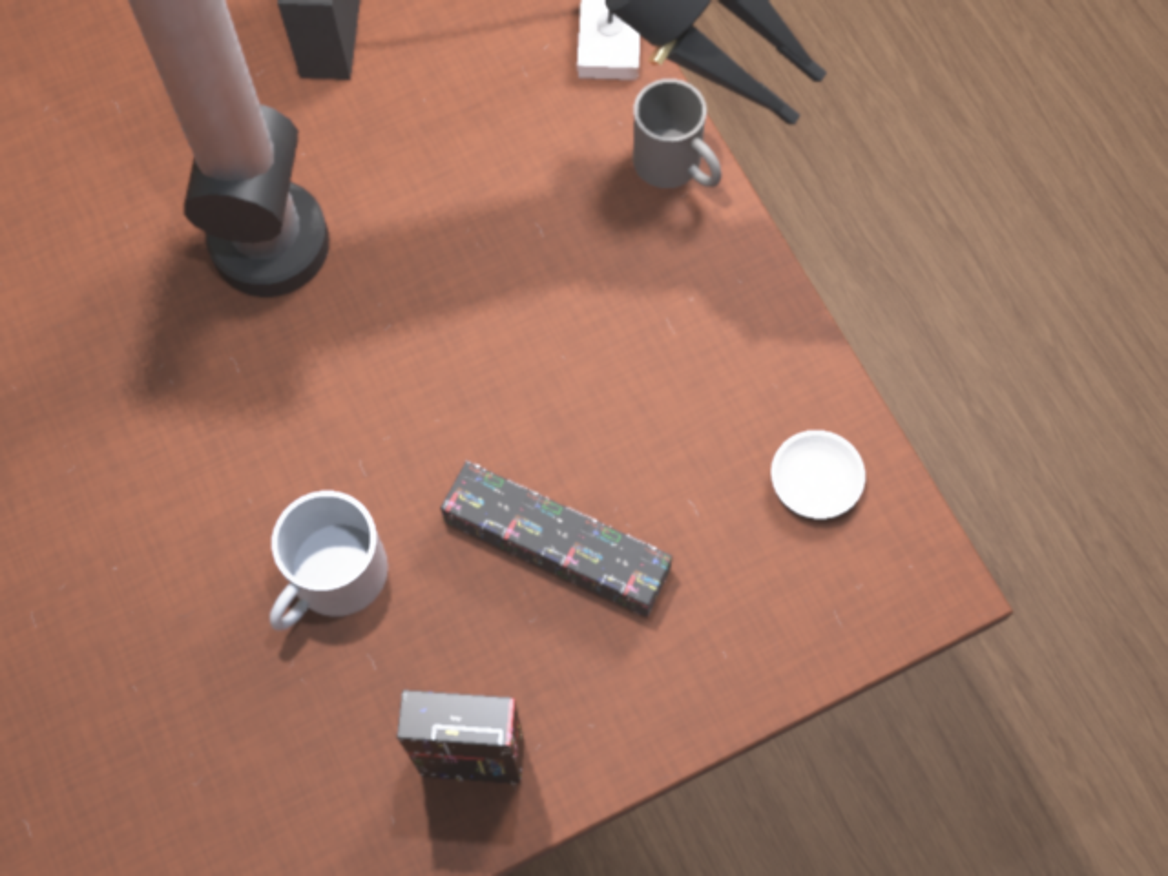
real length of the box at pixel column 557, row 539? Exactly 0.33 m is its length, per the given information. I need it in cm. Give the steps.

Physical size = 33.0 cm, as given
There's nothing to calculate: the length is 33.0 cm.
